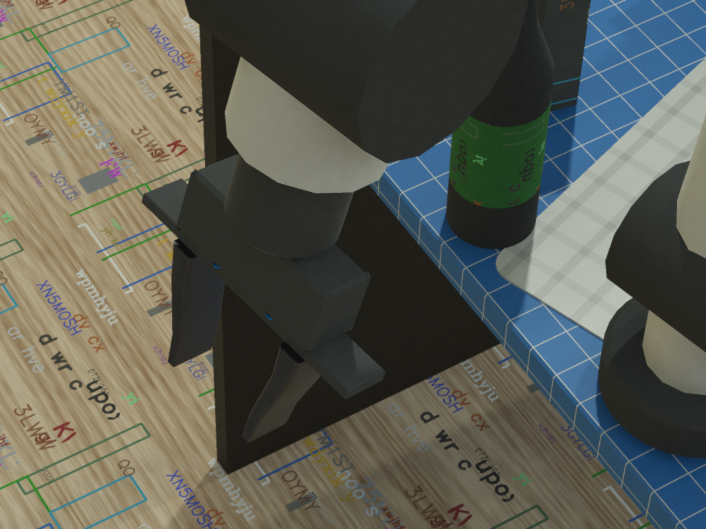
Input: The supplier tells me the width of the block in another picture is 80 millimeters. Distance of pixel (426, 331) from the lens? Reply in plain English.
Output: I'd estimate 2137 millimeters.
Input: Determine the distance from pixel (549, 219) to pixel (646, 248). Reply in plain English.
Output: It comes to 202 millimeters.
